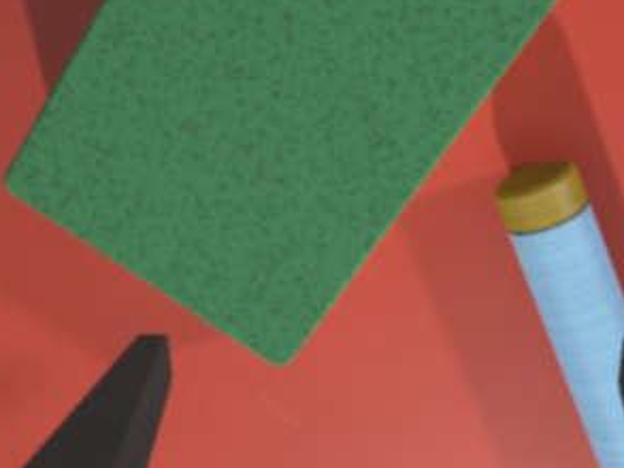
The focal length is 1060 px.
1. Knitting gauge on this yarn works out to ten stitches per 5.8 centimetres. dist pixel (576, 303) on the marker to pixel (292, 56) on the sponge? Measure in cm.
7.8 centimetres
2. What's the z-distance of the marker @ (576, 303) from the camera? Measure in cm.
21.8 centimetres
